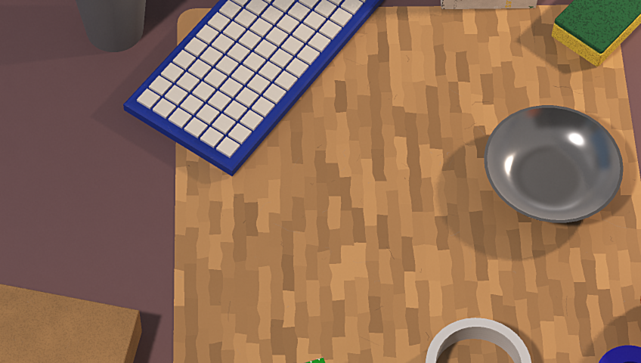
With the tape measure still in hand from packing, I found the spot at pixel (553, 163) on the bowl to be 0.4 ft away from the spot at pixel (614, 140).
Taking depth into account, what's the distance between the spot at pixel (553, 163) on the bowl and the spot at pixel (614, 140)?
0.4 ft.
